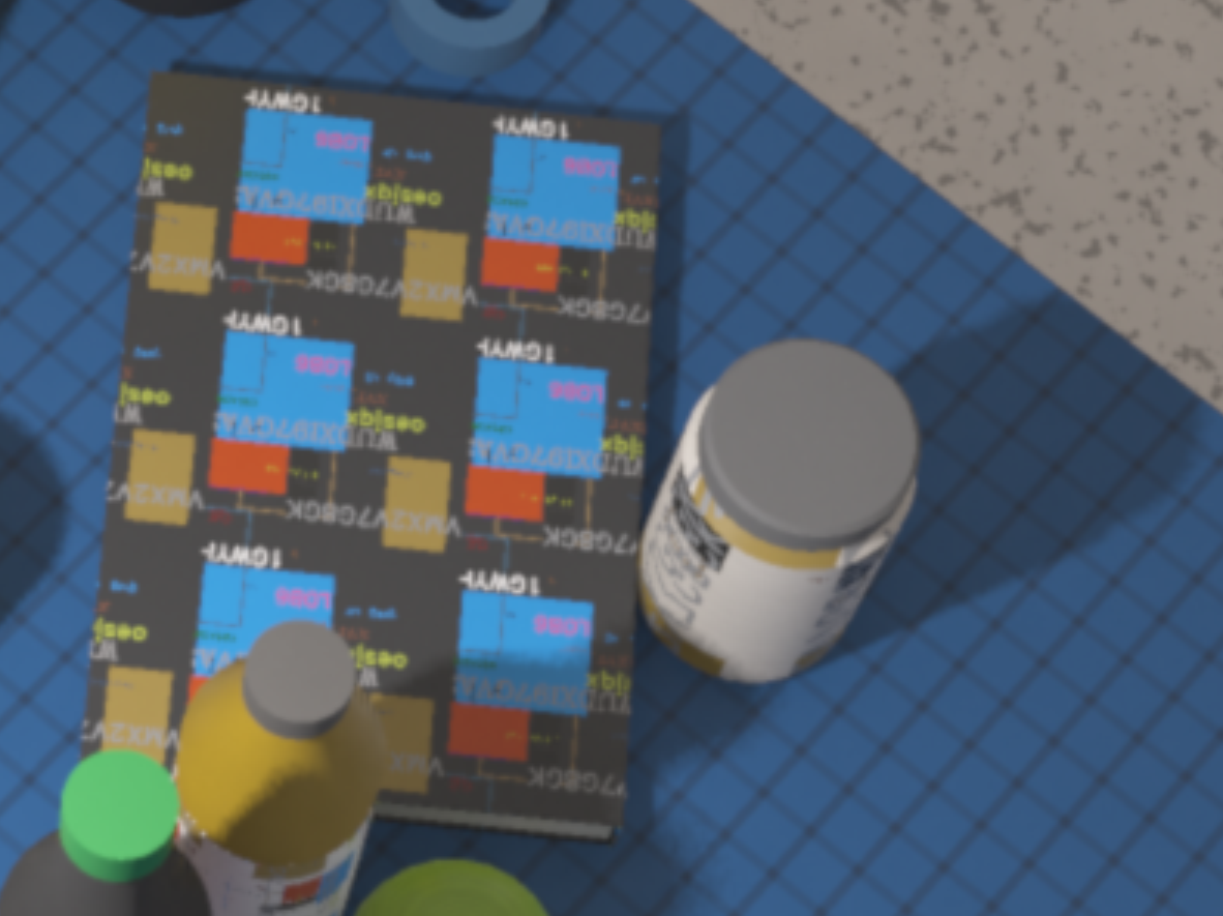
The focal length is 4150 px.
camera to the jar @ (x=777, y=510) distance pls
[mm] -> 1223 millimetres.
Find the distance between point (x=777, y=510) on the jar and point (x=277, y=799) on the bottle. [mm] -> 187 millimetres.
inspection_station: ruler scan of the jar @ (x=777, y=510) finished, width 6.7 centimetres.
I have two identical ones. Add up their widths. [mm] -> 134 millimetres.
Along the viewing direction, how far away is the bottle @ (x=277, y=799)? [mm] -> 1126 millimetres.
